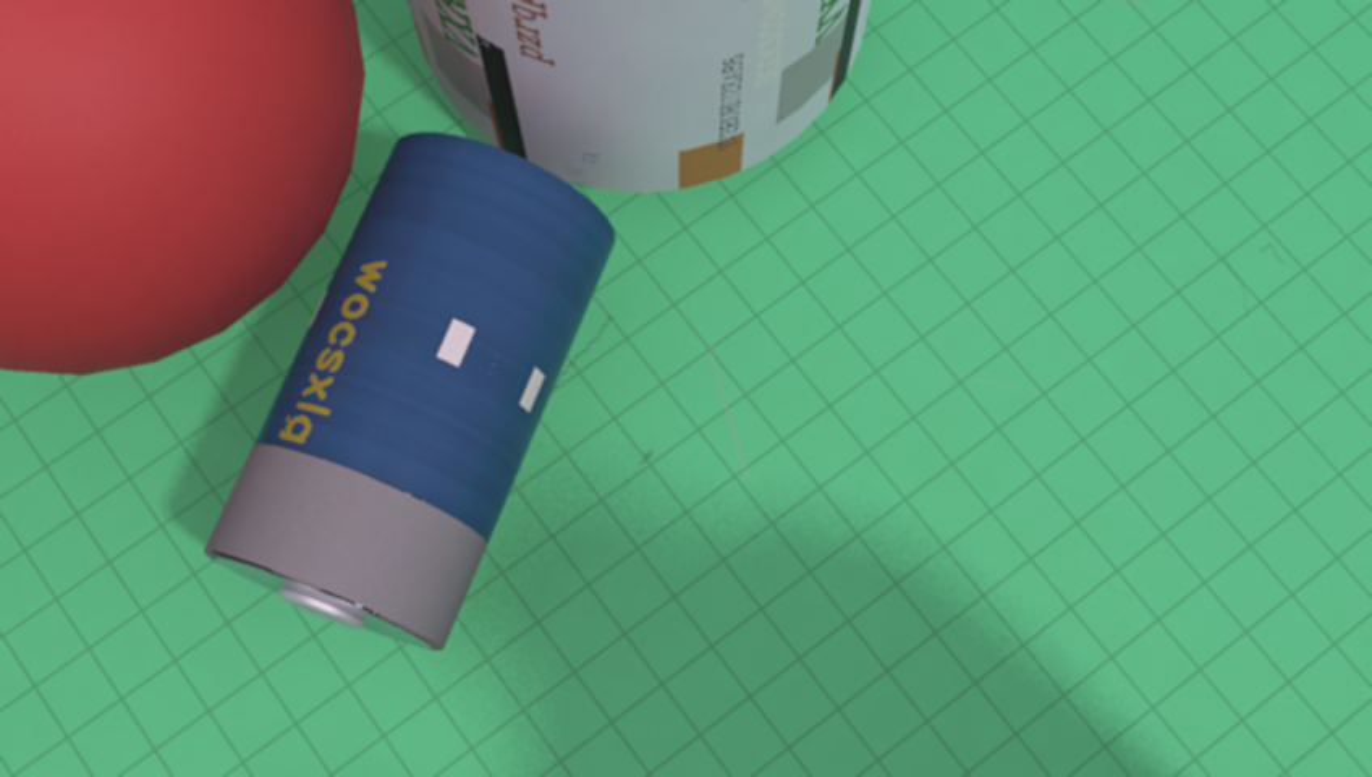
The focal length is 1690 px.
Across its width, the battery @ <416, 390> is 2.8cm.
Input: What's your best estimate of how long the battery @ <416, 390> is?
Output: It's 5.6cm long.
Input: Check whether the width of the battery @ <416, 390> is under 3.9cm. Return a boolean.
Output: true
